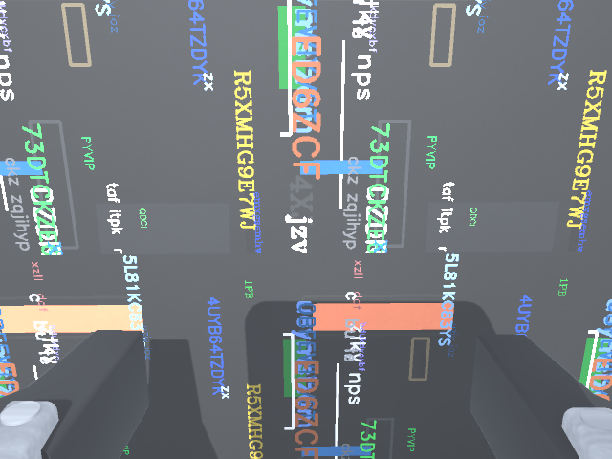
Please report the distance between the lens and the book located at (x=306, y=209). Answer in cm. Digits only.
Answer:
11.2
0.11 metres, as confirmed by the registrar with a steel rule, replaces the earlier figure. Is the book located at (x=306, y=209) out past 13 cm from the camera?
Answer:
No.
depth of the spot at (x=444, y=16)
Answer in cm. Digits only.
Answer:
9.9
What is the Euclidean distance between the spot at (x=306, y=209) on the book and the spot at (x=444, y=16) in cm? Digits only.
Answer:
5.1
